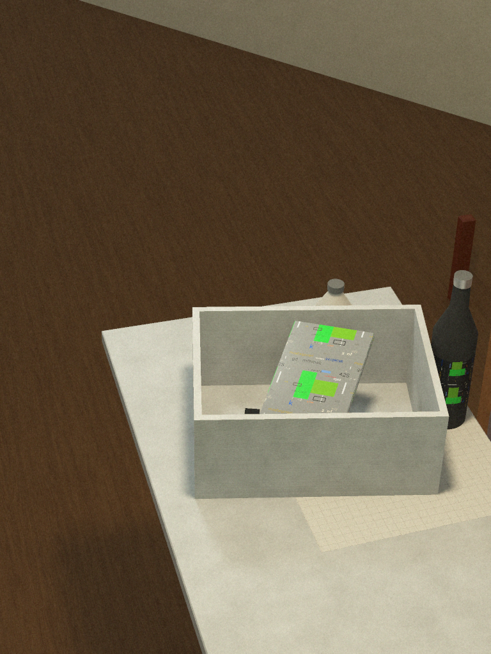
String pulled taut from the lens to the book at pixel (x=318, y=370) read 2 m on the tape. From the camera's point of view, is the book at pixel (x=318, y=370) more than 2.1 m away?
no

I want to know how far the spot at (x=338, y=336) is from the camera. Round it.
Measured from the camera, the spot at (x=338, y=336) is 2 m away.

